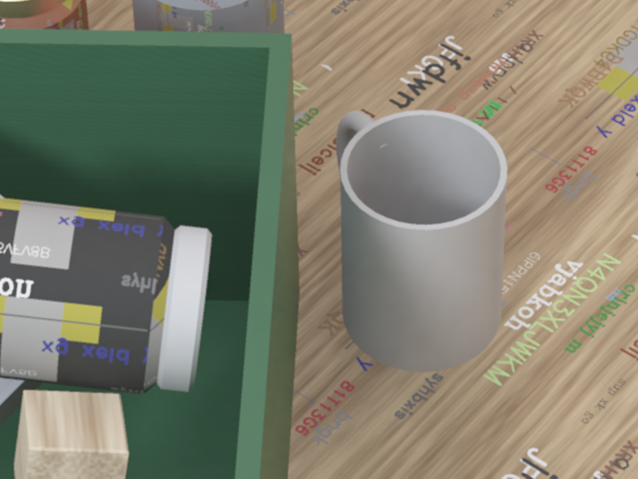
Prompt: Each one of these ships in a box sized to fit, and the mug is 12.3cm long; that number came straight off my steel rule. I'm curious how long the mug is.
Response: 12.3cm

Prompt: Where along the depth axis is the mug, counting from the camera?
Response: 129.1cm

